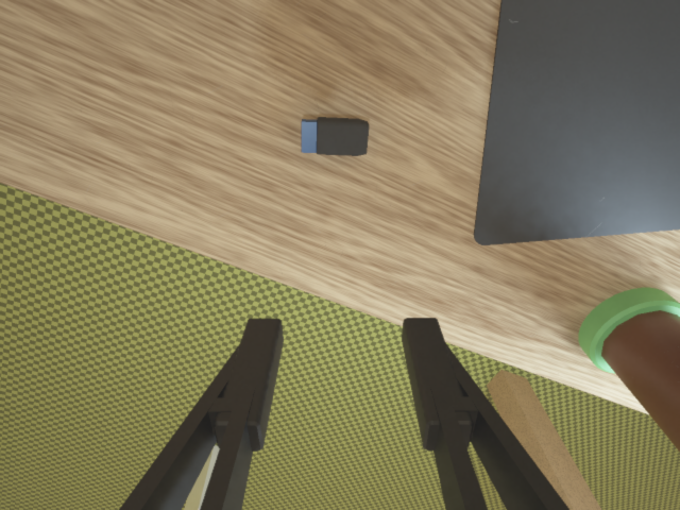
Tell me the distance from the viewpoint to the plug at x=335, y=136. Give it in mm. 260mm
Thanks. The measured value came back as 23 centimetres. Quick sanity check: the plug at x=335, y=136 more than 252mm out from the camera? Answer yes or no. No
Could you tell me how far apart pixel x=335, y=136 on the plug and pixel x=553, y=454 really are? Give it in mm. 1274mm
